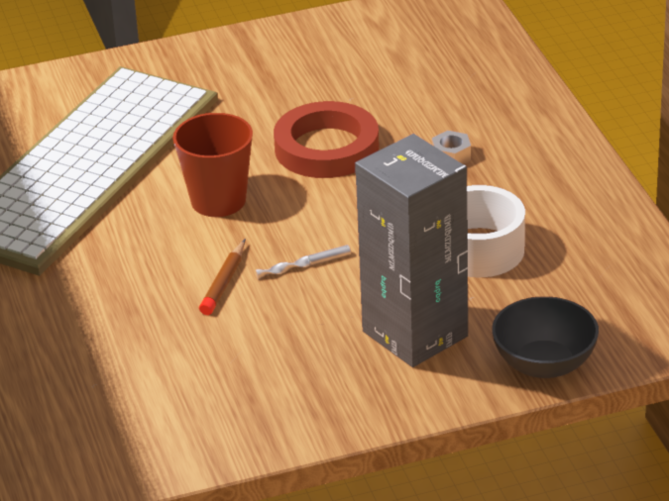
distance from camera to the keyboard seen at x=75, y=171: 2.55 metres
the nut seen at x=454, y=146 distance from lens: 2.57 metres
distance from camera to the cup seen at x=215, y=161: 2.44 metres
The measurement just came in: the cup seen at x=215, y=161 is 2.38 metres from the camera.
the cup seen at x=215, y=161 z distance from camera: 2.38 metres
